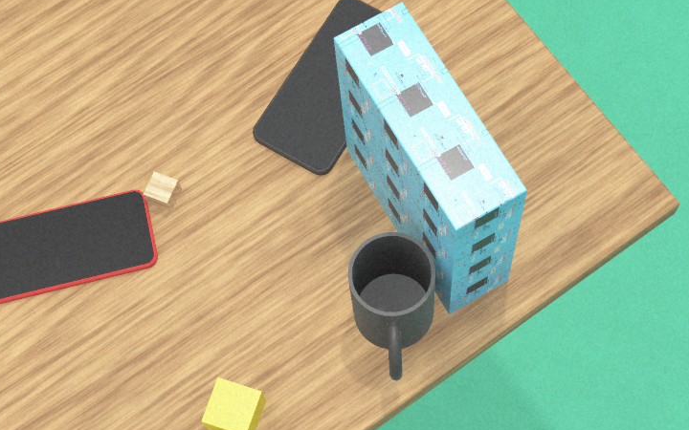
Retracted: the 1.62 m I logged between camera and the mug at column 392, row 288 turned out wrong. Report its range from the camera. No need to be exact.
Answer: 1.16 m.
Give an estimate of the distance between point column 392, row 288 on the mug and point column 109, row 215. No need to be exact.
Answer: 0.24 m.
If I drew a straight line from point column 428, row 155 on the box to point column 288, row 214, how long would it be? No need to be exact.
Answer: 0.25 m.
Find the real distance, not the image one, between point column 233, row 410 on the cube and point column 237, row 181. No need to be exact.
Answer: 0.21 m.
